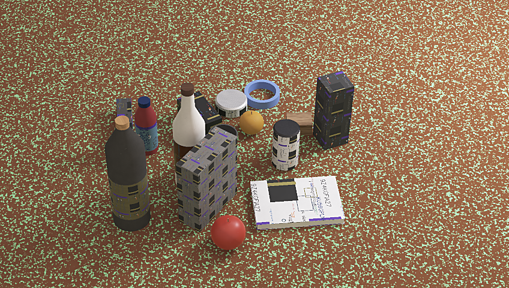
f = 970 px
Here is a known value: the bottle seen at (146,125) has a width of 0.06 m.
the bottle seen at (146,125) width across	0.06 m
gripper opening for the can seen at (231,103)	0.1 m
